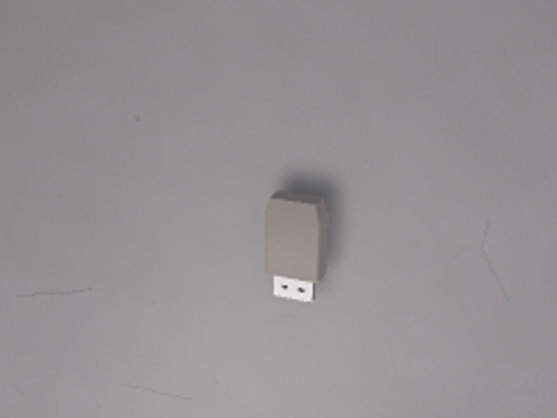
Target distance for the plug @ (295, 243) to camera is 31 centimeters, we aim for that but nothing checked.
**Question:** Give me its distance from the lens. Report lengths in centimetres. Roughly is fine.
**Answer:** around 25 centimeters

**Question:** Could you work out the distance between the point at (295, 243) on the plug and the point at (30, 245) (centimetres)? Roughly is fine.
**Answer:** around 13 centimeters

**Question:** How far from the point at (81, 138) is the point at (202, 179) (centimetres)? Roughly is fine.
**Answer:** around 5 centimeters

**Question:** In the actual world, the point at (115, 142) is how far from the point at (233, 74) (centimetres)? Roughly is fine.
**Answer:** around 6 centimeters

